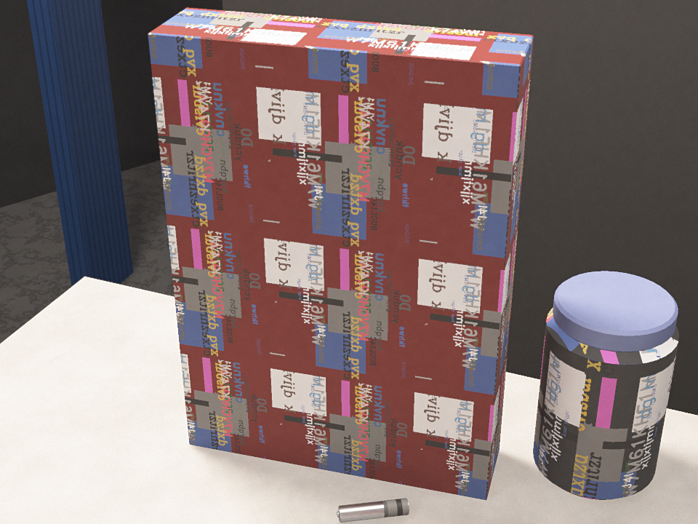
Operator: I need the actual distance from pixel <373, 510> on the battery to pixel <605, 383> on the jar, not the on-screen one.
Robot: 16.4 cm
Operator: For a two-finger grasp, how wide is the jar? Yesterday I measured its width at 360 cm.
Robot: Roughly 7.8 cm. The 360 cm figure must have the wrong number or unit.
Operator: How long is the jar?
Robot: 14.4 cm
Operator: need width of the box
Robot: 21.1 cm
